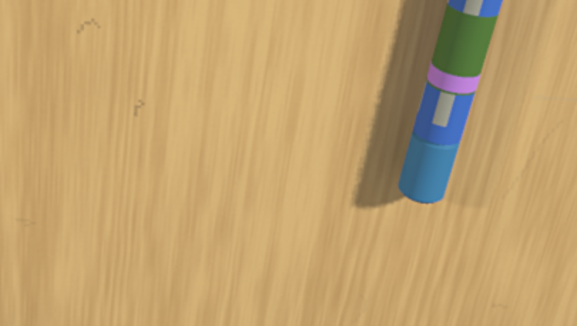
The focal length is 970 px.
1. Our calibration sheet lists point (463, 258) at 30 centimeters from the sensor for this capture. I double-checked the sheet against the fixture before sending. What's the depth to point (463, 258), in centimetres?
30
